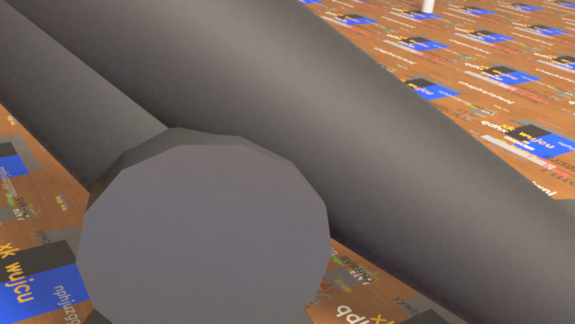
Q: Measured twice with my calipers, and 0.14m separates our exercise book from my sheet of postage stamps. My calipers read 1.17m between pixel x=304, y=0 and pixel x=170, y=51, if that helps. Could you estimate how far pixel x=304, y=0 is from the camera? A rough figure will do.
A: 1.32m from the camera.
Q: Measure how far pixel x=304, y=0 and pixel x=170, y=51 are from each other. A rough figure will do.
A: It comes to 1.17m.
